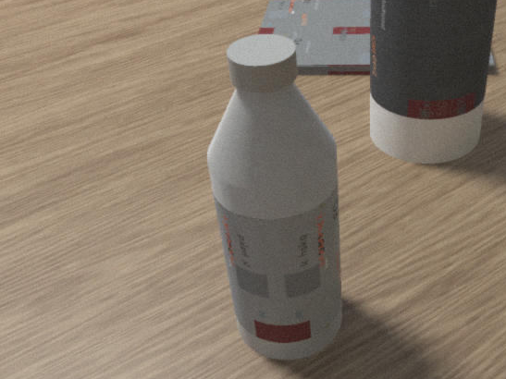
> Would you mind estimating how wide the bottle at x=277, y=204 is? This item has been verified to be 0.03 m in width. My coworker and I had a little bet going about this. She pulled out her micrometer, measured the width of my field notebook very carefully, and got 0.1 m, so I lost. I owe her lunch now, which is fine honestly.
0.03 m
